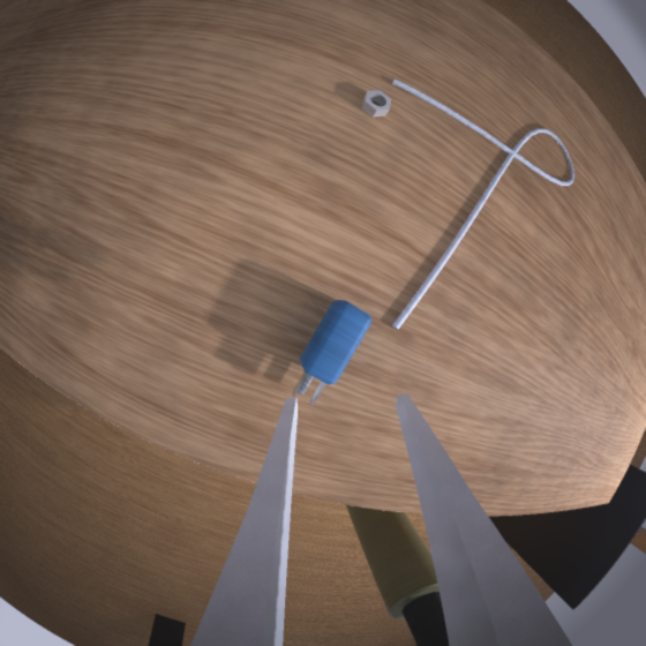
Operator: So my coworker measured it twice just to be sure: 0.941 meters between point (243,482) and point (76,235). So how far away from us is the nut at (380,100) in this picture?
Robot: It's 0.177 meters away.
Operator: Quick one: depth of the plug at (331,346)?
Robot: Depth: 0.165 meters.
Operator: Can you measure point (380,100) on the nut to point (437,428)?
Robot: 0.267 meters
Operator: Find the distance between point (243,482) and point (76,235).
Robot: You said it's 0.941 meters.
